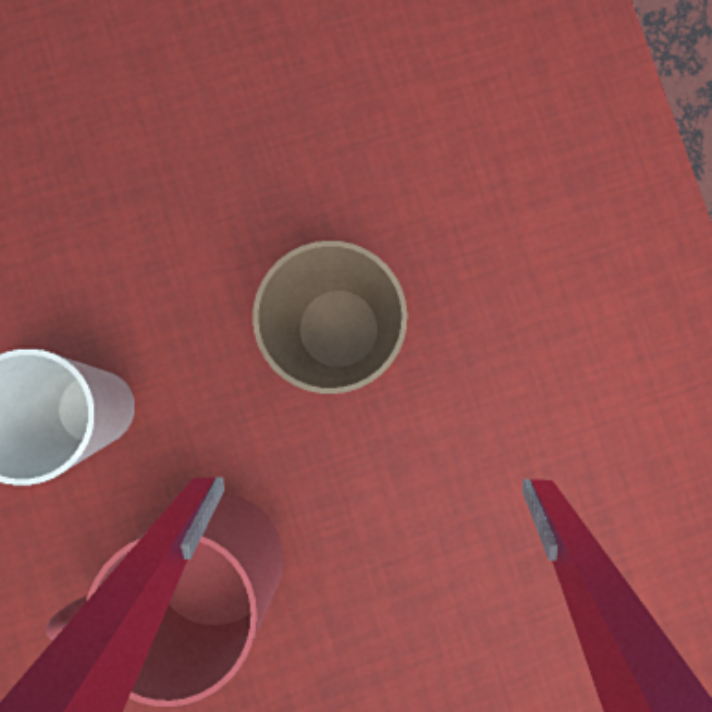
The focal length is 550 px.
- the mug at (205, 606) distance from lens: 37.5 cm
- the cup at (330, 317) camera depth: 37.9 cm
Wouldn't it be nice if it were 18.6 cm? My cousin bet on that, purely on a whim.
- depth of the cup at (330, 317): 37.9 cm
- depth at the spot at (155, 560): 12.7 cm
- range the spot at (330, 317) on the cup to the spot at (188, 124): 17 cm
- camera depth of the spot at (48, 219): 39.1 cm
